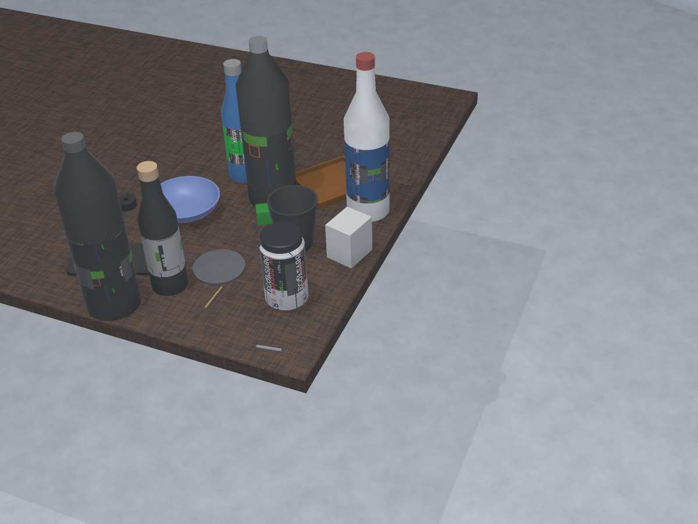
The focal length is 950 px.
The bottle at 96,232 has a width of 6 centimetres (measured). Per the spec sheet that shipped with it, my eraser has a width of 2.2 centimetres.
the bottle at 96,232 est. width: 6 centimetres.
